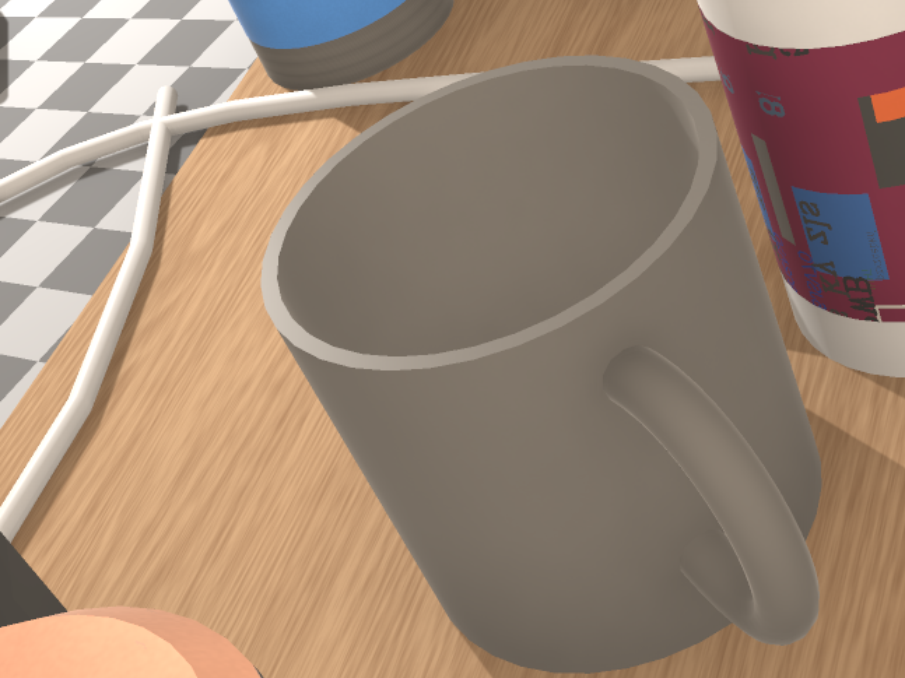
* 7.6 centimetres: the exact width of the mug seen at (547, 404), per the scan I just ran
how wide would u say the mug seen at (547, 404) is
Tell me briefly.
The width of the mug seen at (547, 404) is 7.6 centimetres.
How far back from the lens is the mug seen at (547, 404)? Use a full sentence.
The scene depth at the mug seen at (547, 404) is 24.9 centimetres.
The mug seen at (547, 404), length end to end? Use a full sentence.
Along its longest axis, the mug seen at (547, 404) measures 11.1 centimetres.
